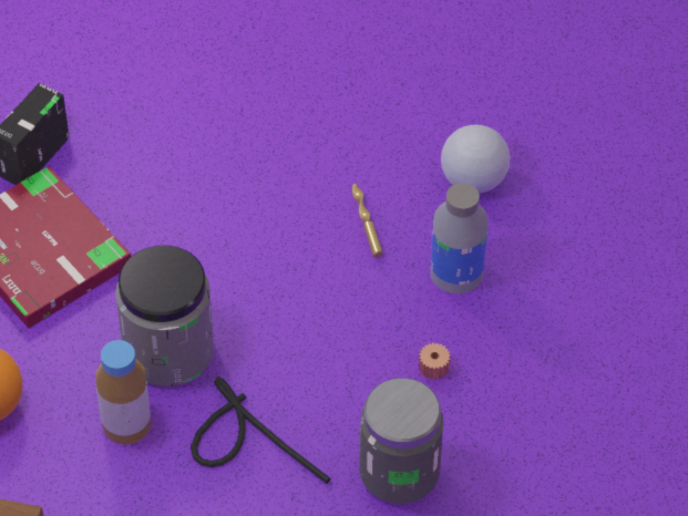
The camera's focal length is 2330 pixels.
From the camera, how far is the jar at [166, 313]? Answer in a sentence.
Its depth is about 2.06 m.

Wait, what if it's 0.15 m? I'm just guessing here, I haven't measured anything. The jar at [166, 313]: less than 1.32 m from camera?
no

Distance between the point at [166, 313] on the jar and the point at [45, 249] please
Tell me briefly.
approx 0.21 m

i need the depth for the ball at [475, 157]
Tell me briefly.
Looks like 2.24 m.

